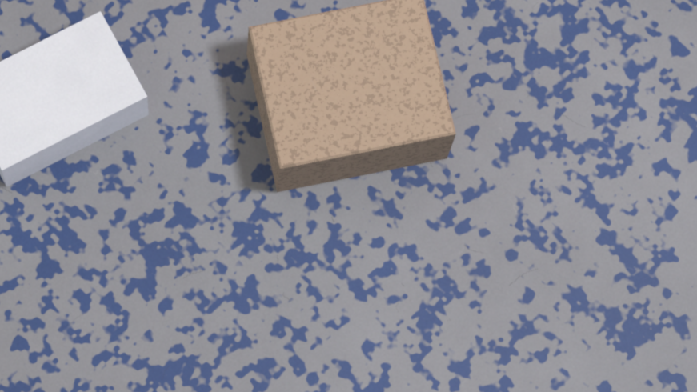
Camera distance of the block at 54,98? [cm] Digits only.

92.3

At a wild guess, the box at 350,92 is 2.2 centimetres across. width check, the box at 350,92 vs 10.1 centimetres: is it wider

No.

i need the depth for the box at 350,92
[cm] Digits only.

91.2

